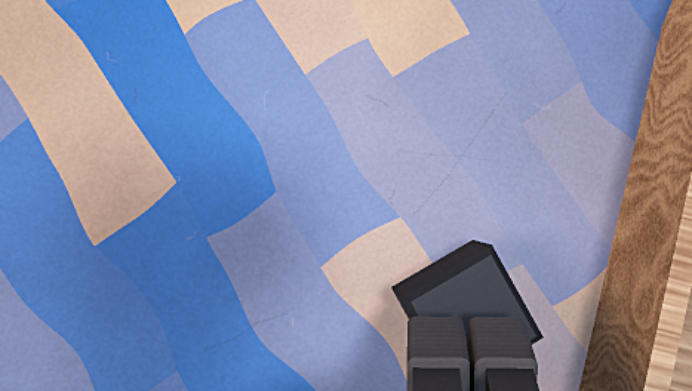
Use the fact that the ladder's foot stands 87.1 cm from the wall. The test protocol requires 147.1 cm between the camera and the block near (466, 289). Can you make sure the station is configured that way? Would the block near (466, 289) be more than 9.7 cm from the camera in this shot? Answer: yep
